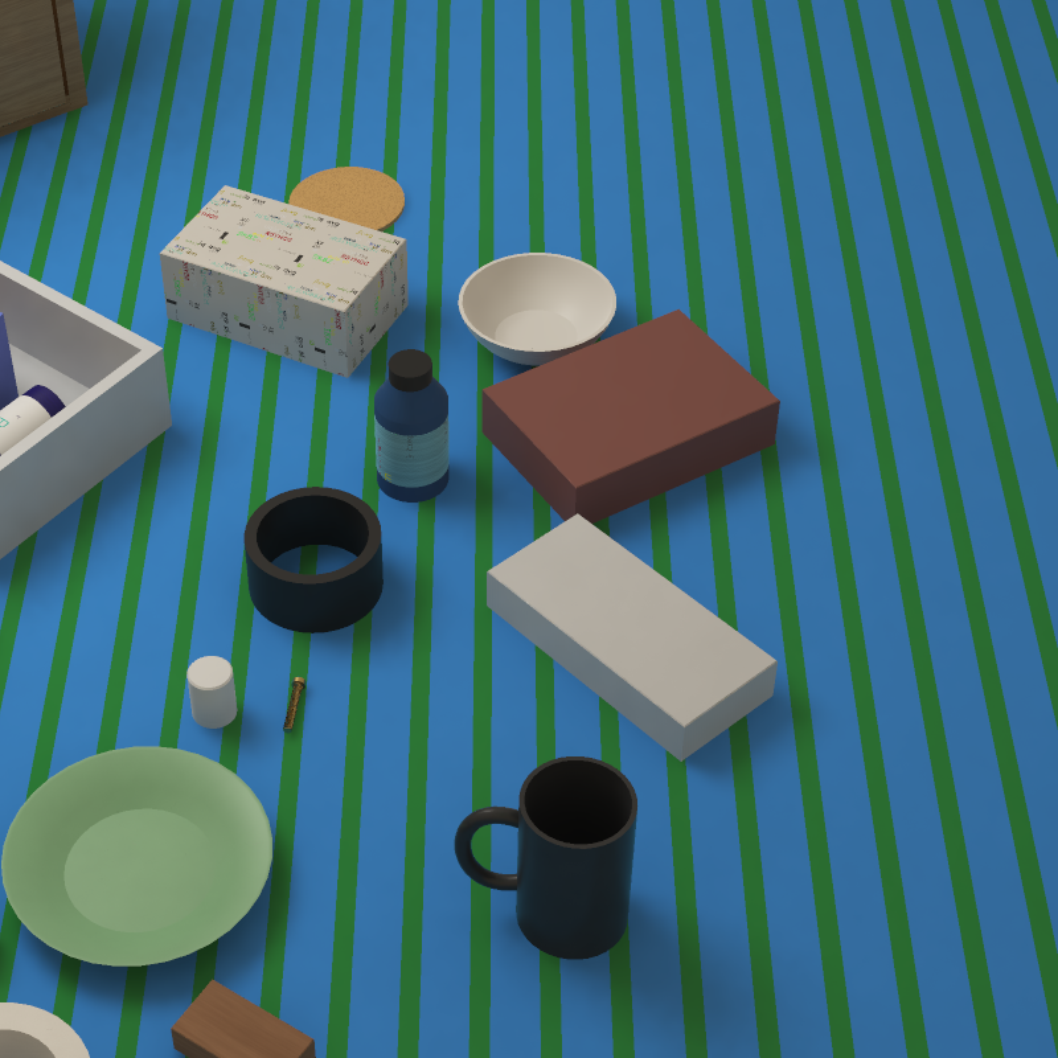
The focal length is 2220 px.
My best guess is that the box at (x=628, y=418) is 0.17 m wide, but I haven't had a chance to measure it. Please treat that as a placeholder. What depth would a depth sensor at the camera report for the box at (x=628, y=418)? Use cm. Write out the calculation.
Real size ≈ 18.0 cm
Endpoints: (514, 466), (743, 368)
Size in pixels = √((743 - 514)² + (466 - 368)²) = 249 px
Distance from the camera = focal length · real size / size in pixels = 2220 · 18.0 / 249 = 160.5 cm
